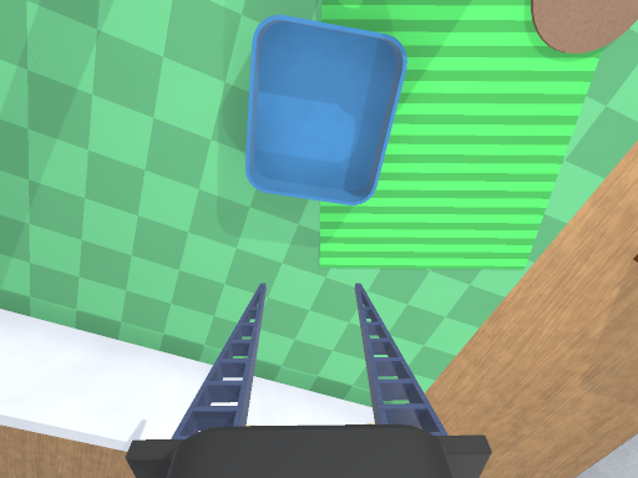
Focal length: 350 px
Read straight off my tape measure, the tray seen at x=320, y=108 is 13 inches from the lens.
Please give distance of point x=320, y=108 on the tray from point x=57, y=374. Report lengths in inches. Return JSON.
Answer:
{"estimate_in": 17}
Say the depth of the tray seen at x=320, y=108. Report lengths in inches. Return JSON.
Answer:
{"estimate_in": 13}
